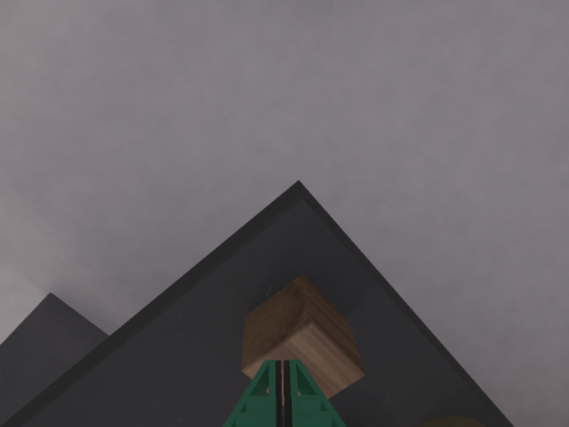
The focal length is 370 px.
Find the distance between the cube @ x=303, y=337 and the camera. roughly 179 millimetres
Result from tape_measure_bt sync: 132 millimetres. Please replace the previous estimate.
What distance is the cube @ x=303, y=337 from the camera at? 132 millimetres
